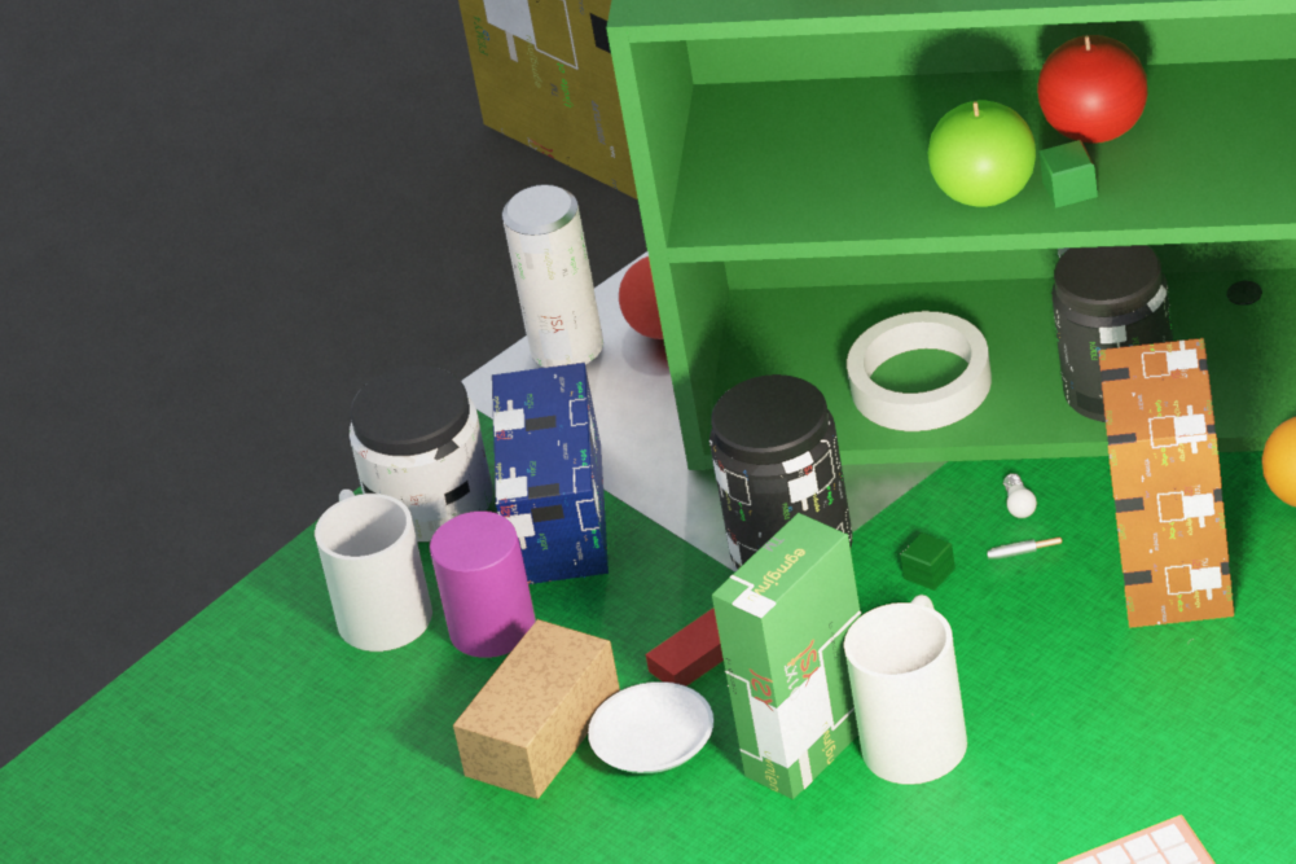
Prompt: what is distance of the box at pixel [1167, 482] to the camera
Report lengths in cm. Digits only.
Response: 359

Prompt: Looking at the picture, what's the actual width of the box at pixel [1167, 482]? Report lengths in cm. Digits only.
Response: 7

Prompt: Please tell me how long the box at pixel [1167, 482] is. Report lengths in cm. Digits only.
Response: 19

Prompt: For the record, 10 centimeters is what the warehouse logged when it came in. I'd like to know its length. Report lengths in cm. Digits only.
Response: 10

